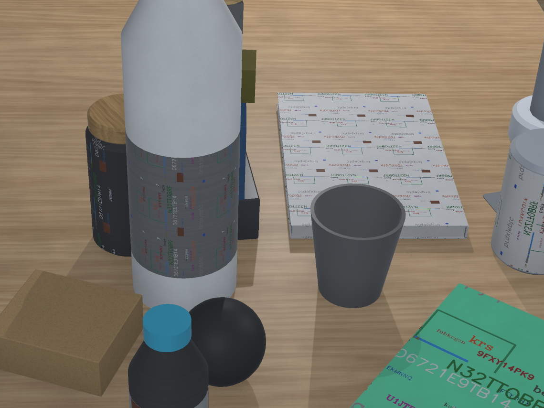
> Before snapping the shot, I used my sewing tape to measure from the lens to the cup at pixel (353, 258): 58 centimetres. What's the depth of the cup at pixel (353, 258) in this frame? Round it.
58 centimetres.
